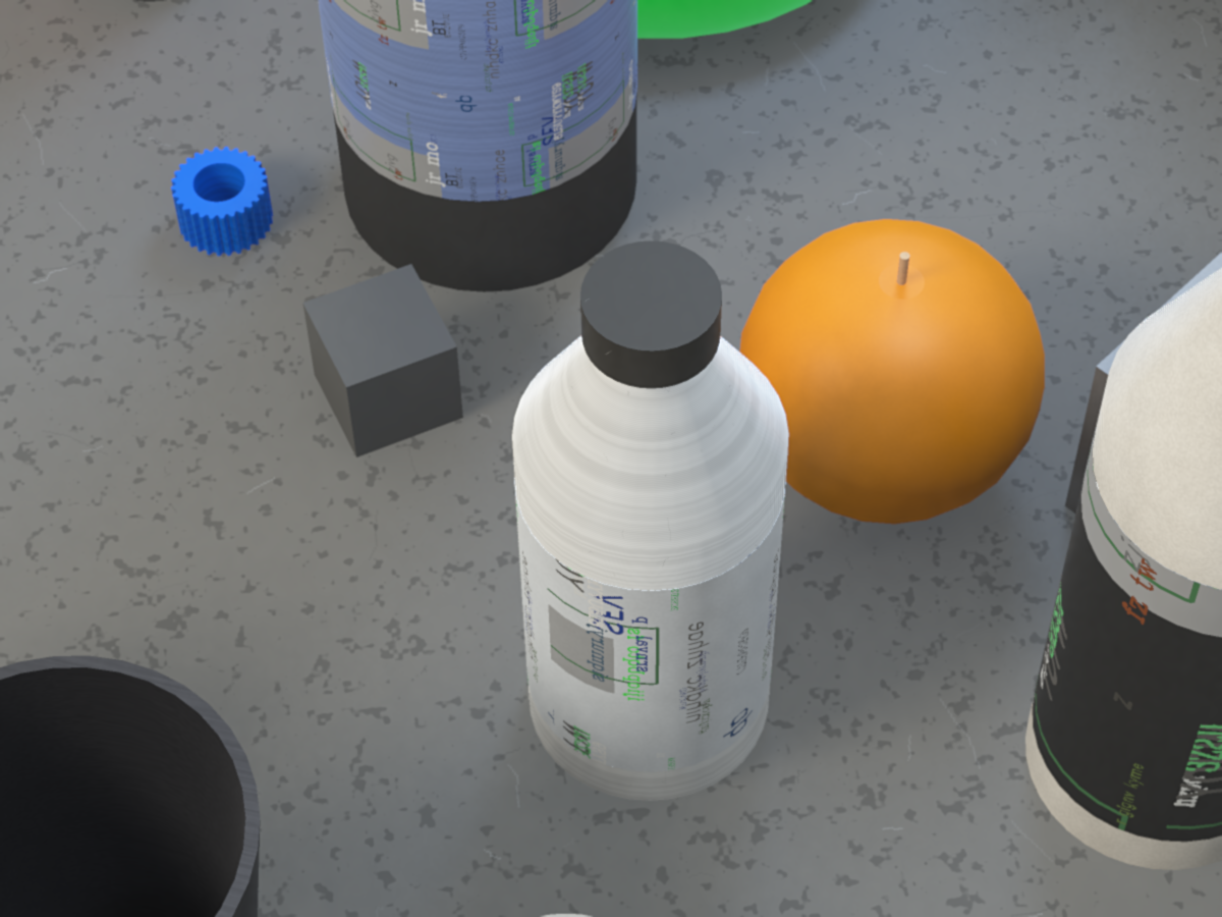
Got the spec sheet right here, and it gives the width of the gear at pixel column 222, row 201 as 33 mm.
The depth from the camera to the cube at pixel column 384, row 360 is 876 mm.
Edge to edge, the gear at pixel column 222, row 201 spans 33 mm.
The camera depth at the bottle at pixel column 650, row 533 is 710 mm.
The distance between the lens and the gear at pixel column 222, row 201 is 969 mm.
